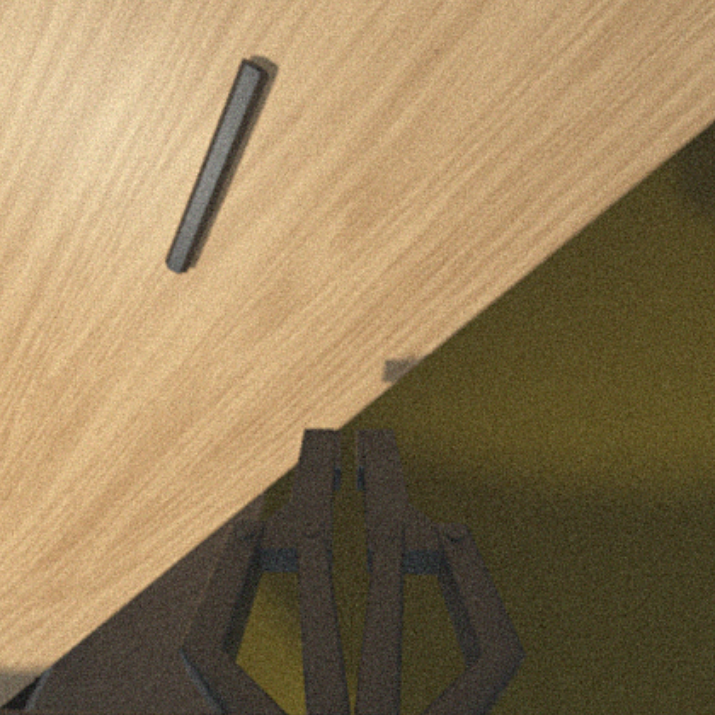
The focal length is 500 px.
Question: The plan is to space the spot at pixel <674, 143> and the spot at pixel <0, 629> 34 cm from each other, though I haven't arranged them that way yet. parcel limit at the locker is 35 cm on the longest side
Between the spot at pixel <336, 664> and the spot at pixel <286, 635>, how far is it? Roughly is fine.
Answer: 67 cm

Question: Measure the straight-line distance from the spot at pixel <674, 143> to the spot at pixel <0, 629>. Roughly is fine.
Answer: 41 cm

